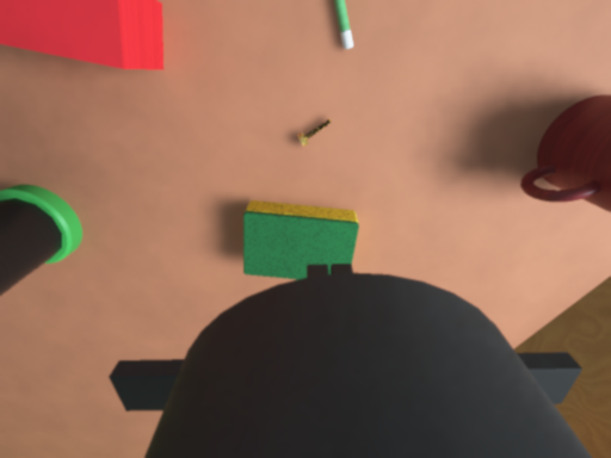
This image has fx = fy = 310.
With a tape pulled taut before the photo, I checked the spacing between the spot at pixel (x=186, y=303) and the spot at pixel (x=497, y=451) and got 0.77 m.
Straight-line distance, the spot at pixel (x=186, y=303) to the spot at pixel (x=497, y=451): 0.77 m.
